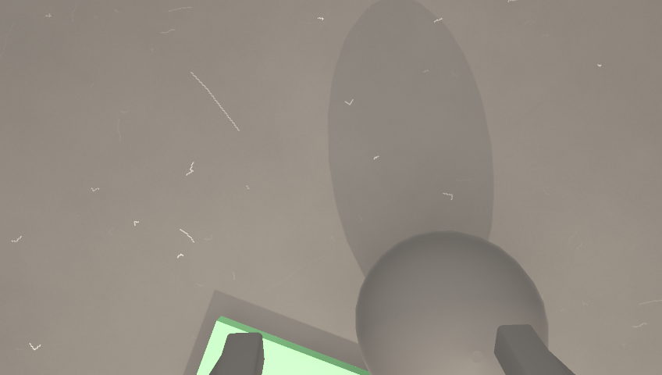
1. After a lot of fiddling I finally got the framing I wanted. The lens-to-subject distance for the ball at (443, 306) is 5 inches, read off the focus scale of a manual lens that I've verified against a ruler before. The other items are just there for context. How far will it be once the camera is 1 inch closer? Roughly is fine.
4 inches
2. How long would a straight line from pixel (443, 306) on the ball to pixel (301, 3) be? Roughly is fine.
about 6 inches
